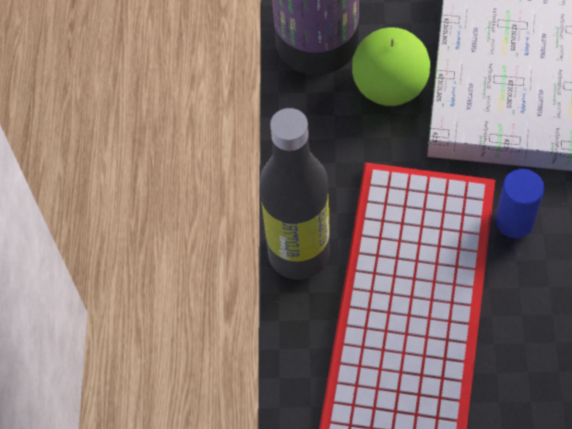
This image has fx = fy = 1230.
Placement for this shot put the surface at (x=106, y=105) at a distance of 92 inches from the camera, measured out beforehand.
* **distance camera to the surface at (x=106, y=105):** 92 inches
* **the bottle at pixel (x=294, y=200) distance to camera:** 41.2 inches
